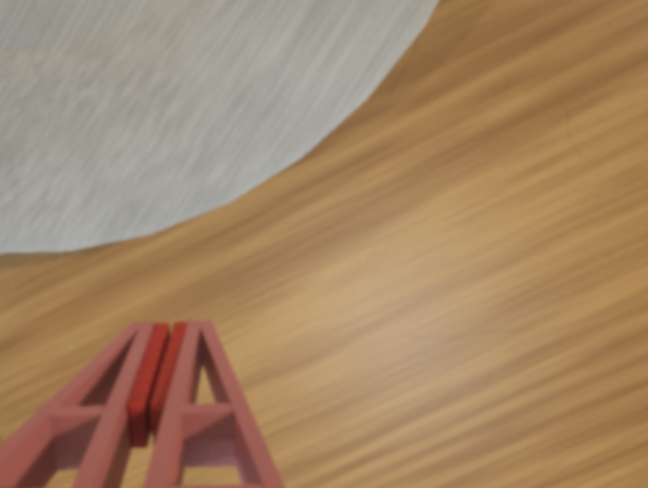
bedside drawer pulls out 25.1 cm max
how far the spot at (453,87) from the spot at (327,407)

9.8 cm

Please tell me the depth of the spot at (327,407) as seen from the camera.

22 cm

